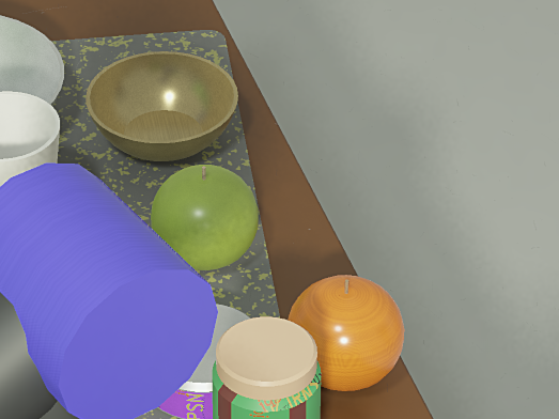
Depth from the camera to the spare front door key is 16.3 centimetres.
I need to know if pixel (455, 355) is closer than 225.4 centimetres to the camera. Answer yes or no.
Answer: No
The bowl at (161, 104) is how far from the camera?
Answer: 180.1 centimetres
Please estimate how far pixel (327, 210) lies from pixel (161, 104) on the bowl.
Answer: 108.8 centimetres
